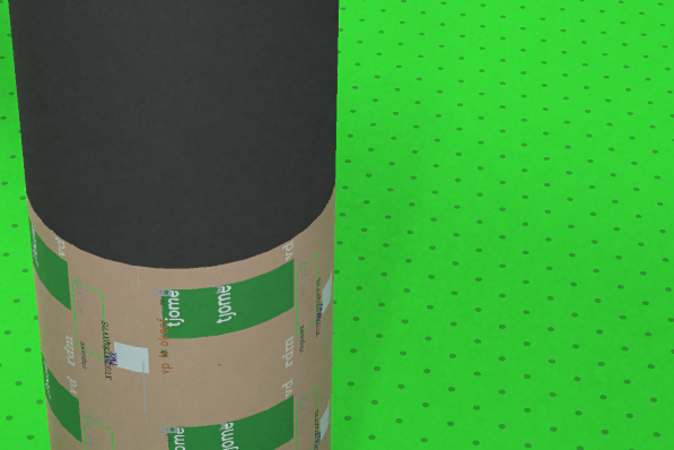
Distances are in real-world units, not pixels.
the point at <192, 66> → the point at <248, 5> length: 2.1cm
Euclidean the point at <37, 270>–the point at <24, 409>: 16cm
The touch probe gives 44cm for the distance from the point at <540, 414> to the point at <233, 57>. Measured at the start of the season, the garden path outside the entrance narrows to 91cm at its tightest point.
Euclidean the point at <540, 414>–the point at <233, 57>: 44cm
